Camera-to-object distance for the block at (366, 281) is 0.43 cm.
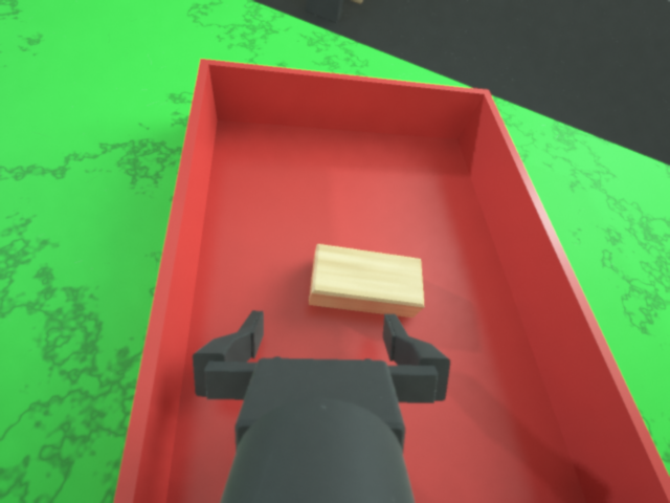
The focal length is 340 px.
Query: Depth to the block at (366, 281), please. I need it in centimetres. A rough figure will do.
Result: I think there's been a mix-up: it looks like 19 cm, not 0.43 cm.
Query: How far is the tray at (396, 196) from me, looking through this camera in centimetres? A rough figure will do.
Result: ~25 cm.
